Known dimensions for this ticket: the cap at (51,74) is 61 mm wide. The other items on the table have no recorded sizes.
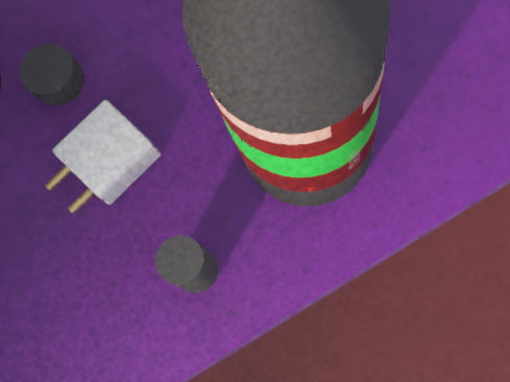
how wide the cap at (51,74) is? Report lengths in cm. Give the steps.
Actual size = 6.1 cm, as given
So the width is 6.1 cm.
